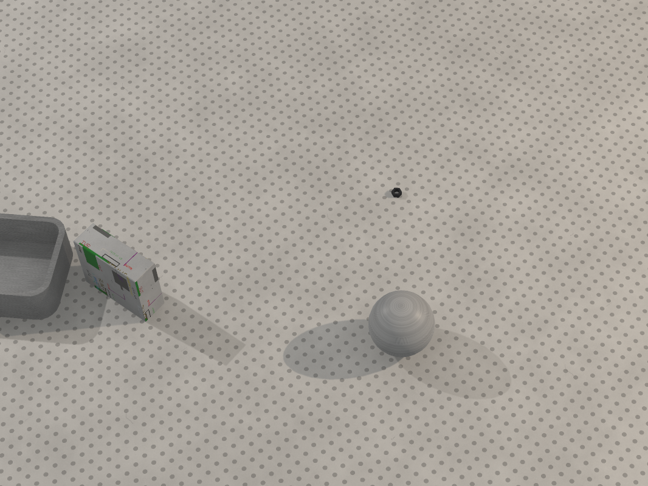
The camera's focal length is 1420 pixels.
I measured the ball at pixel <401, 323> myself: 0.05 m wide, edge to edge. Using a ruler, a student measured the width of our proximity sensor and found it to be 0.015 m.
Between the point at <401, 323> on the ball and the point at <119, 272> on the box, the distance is 0.22 m.
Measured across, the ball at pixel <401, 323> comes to 0.05 m.
